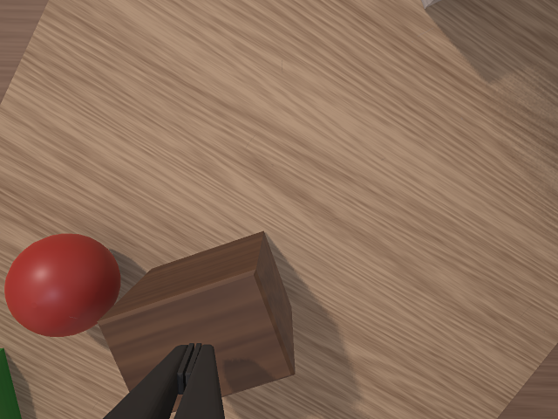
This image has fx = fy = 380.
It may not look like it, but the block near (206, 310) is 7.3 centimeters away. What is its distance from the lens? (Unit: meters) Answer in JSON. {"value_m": 0.073}
